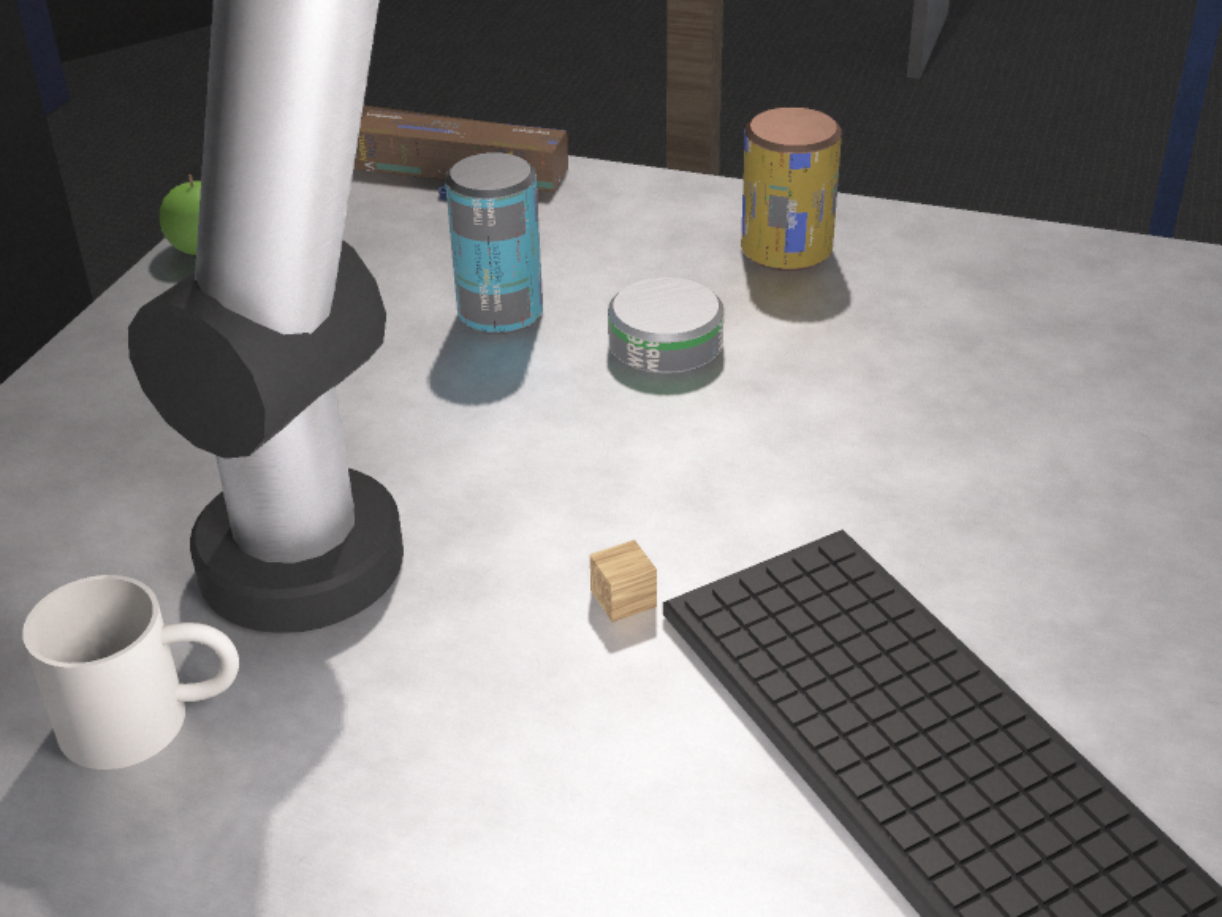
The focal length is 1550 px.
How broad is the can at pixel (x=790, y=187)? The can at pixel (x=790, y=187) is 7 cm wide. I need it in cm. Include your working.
Physical size = 7.0 cm (your figure)
So the width is 7.0 cm.
